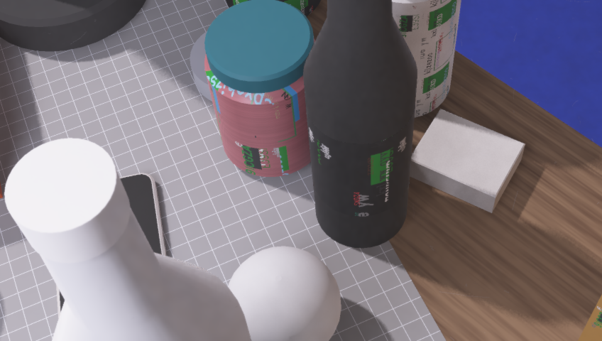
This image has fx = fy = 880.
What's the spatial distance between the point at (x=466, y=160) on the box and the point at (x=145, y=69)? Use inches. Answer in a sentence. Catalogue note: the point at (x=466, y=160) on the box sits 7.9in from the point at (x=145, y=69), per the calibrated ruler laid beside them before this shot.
In the real scene, the point at (x=466, y=160) on the box and the point at (x=145, y=69) are separated by 7.9in, point to point.
